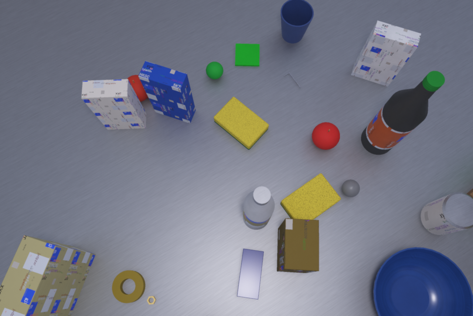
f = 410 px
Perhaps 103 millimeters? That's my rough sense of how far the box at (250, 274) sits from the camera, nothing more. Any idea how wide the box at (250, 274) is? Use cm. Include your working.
Distance from the camera ≈ 85.4 cm
Opposite edges: (240, 272), (260, 275)
Apparent span = √((260 - 240)² + (275 - 272)²) = 20 px
True span = distance from the camera × apparent span / focal length = 85.4 × 20 / 410 = 4.2 cm
